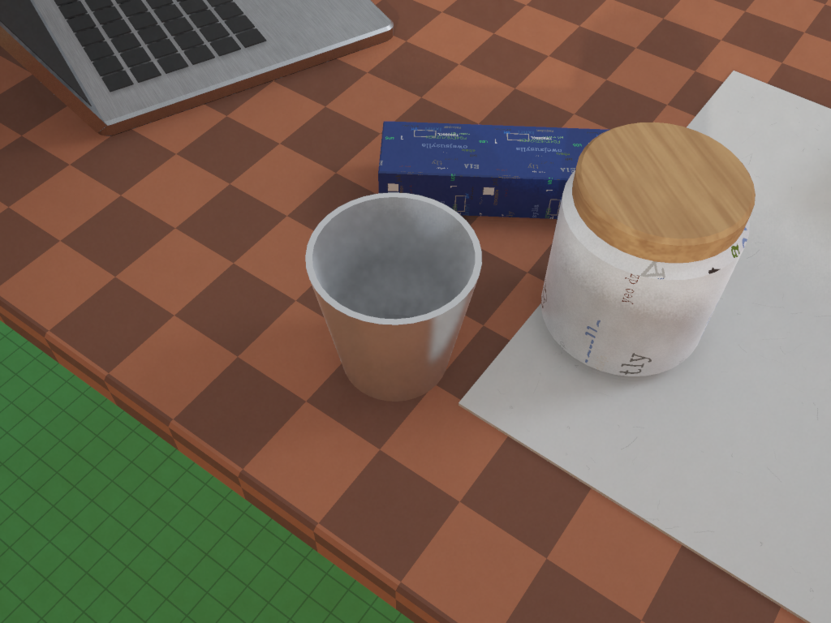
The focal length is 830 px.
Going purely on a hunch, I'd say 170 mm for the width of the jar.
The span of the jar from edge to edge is 81 mm.
